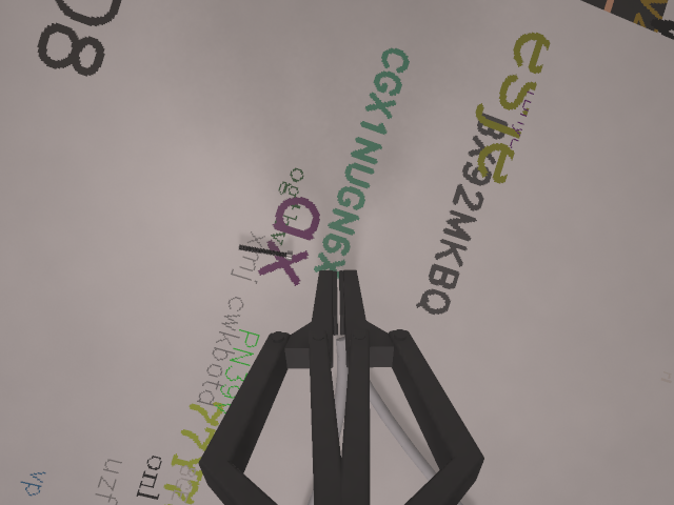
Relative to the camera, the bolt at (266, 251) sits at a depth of 17.5 centimetres.
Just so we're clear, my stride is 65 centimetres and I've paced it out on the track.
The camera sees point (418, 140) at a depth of 18.4 centimetres.
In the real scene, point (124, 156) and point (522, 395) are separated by 23.3 centimetres, point to point.
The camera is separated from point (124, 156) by 17.1 centimetres.
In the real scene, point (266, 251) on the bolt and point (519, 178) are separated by 13.5 centimetres, point to point.
